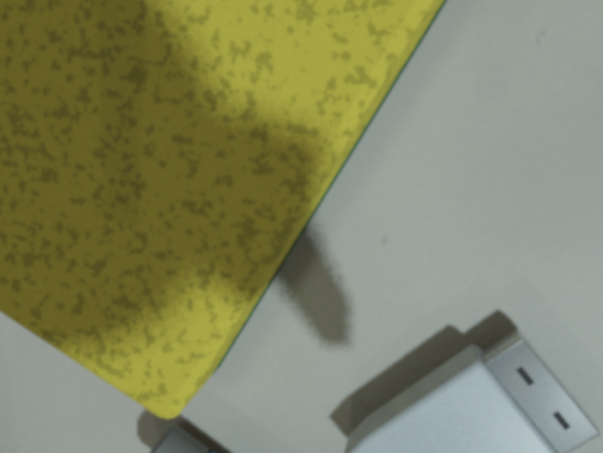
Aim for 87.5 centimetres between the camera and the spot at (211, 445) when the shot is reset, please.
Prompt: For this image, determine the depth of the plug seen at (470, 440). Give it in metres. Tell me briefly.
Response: Around 0.117 m.

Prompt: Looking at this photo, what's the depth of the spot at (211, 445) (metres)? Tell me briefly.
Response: Approximately 0.14 m.

